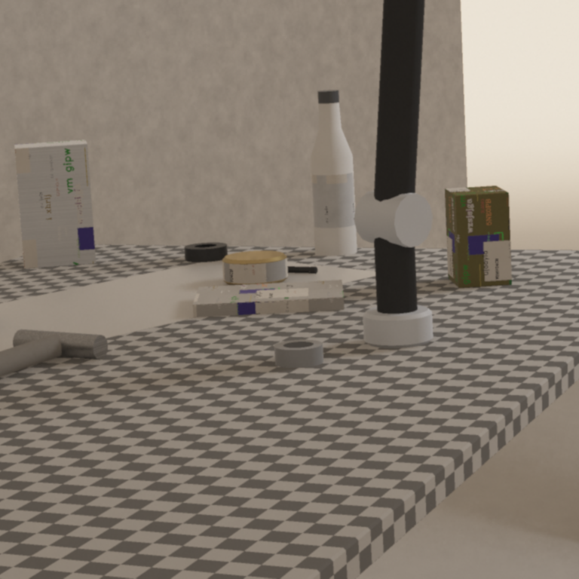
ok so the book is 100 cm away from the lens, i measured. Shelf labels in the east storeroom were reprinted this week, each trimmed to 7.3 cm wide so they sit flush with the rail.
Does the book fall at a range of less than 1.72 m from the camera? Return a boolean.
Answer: True
